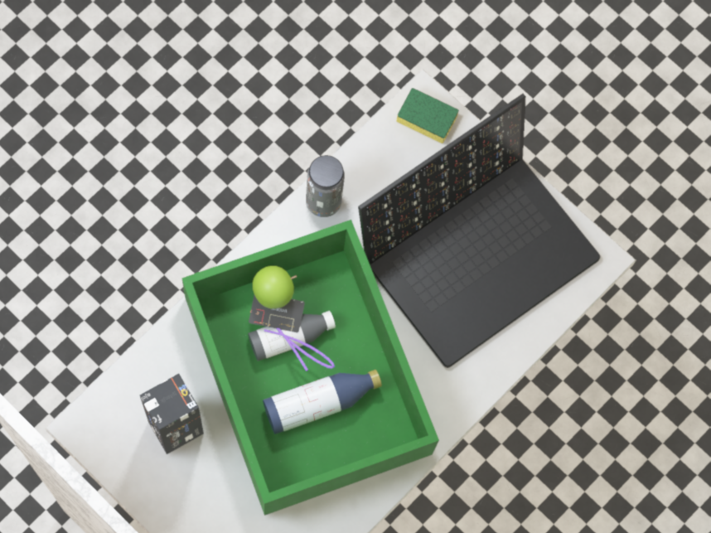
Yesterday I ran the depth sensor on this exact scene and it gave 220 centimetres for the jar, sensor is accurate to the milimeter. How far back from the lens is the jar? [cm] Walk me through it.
Distance from the camera ≈ 220.0 cm (from the question)
So the depth is 220.0 cm.
